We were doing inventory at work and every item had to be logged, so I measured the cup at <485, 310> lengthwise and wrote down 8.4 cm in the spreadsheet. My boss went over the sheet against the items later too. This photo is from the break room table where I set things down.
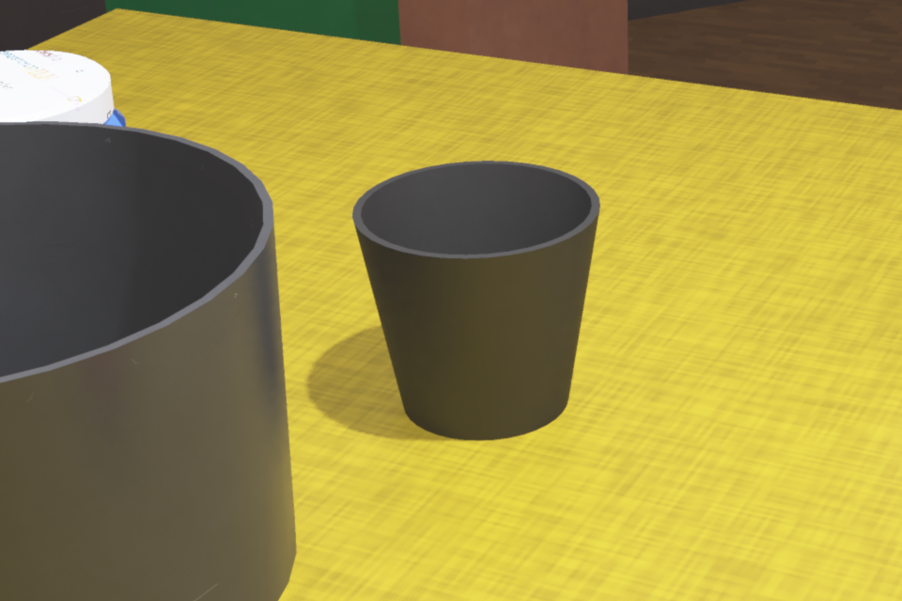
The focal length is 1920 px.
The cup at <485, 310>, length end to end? No need to estimate: it's 8.4 cm.
